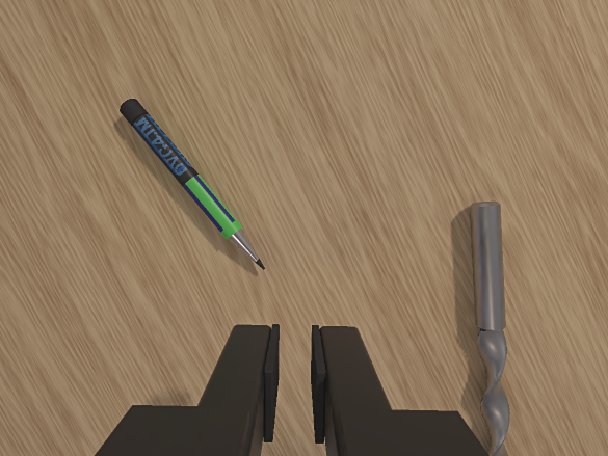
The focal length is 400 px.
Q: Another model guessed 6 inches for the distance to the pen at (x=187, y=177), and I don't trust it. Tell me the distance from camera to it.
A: 7 inches
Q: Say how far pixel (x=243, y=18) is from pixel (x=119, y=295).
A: 6 inches
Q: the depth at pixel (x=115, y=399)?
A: 8 inches
